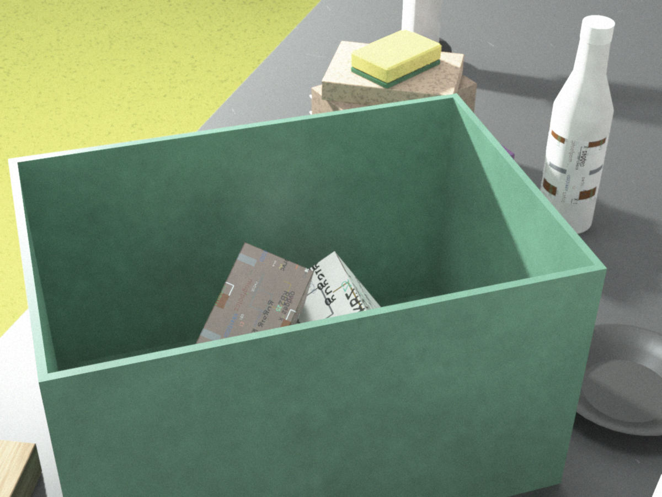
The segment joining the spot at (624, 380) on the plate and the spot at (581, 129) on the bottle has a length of 0.261 metres.
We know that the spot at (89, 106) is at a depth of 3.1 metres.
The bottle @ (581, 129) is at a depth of 1.036 metres.
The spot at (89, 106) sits 3.1 metres from the camera.
